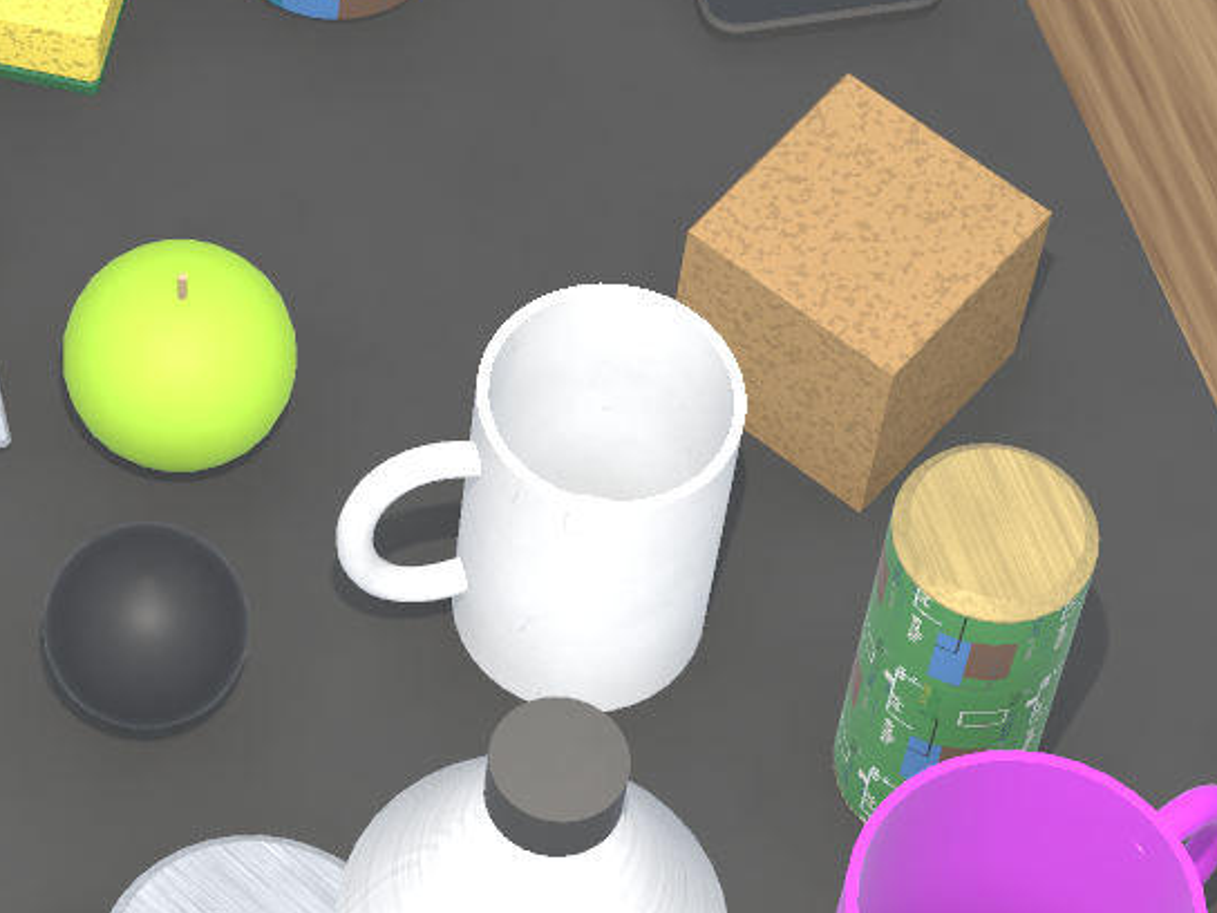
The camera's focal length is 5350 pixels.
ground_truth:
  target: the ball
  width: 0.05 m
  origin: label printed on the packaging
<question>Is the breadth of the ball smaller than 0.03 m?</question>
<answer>No</answer>
